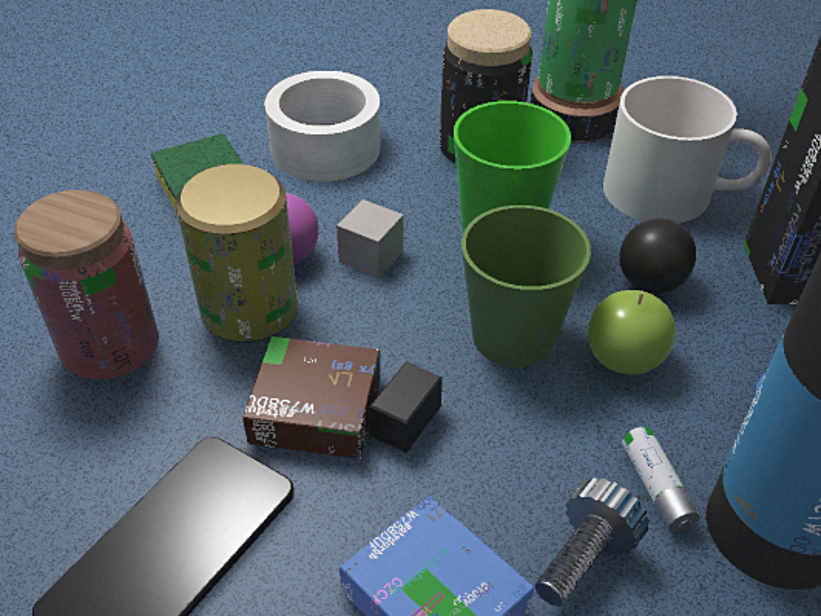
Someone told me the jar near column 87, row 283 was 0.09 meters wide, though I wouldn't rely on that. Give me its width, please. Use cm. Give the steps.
Distance ≈ 60.7 cm
Endpoints: (36, 301), (139, 267)
Size in the image = sqrt((139 - 36)^2 + (301 - 267)^2) = 108 px
Focal length ≈ 930 px
Actual size = distance * size in the image / focal length = 60.7 * 108 / 930 = 7.0 cm
